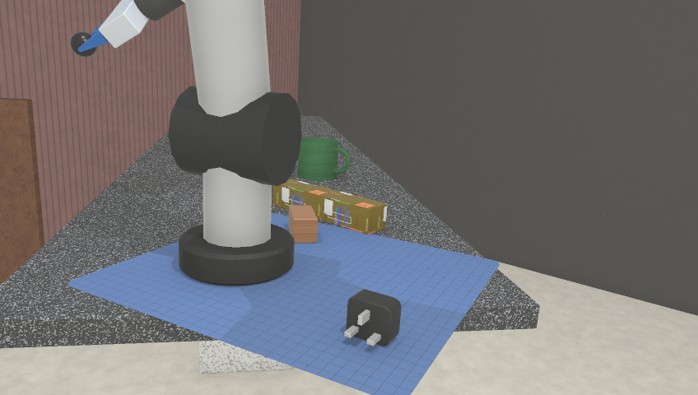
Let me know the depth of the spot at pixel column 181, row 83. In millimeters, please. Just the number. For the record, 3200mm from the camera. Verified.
3200
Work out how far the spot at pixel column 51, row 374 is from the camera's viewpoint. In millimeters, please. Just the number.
1914
